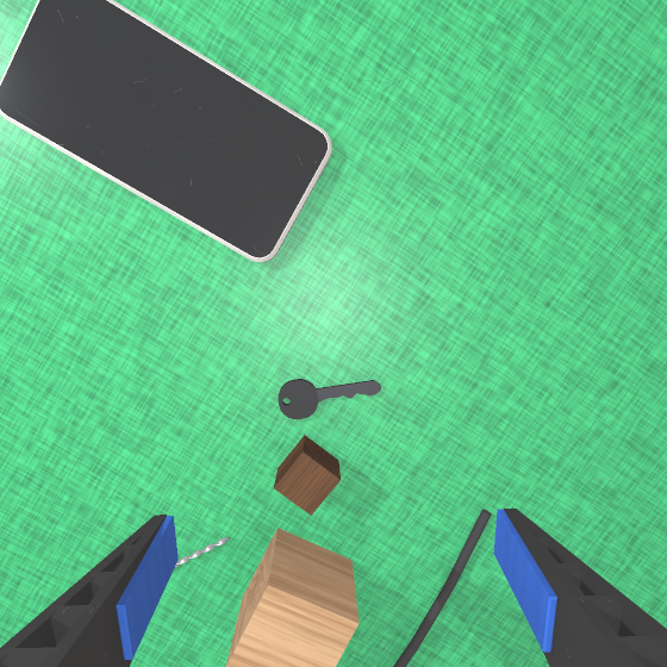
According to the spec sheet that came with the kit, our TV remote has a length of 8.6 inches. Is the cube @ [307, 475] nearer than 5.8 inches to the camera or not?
no
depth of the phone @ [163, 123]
8.2 inches
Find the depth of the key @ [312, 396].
9.1 inches
